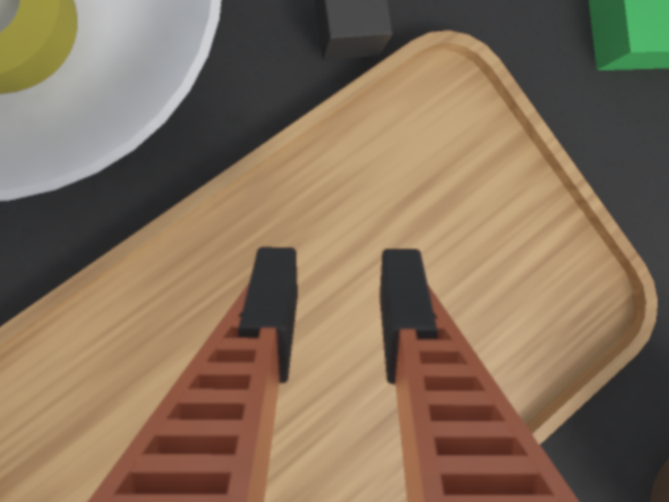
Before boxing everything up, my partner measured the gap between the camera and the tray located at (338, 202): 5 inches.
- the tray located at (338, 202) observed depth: 5 inches
